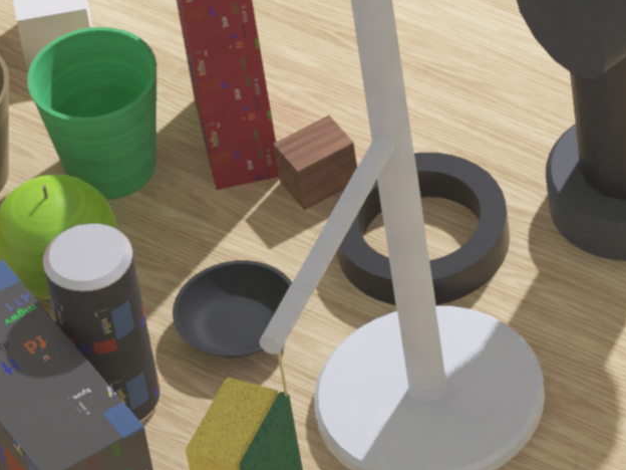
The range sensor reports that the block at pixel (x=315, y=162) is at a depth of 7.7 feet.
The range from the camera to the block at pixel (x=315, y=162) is 7.7 feet.
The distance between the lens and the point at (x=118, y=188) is 7.8 feet.
